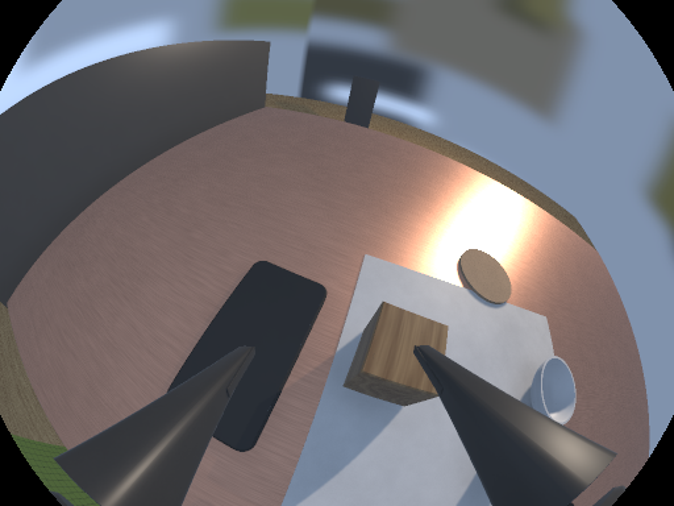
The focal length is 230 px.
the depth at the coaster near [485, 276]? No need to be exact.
Somewhere near 26 cm.

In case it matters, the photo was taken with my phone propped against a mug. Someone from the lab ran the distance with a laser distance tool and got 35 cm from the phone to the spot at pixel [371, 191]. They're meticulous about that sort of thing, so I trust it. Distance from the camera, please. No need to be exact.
35 cm, as you mentioned.

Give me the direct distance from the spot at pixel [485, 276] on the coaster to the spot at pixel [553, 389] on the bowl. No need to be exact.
I get 18 cm.

